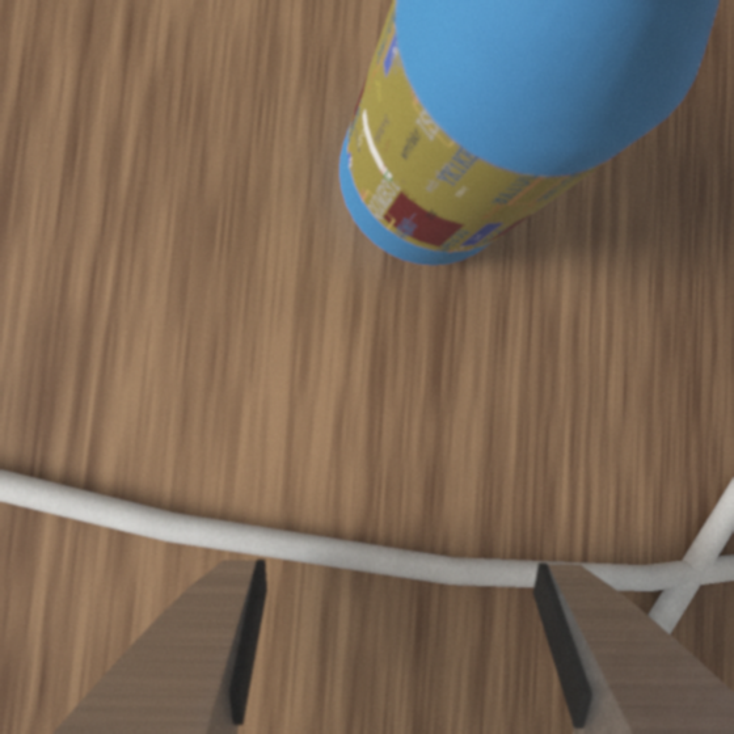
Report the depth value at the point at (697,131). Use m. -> approx. 0.194 meters
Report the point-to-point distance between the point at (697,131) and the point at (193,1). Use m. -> approx. 0.152 meters
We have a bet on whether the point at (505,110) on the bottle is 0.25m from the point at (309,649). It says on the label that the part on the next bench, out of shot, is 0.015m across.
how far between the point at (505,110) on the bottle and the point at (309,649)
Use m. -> approx. 0.134 meters
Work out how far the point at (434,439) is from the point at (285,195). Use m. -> approx. 0.077 meters
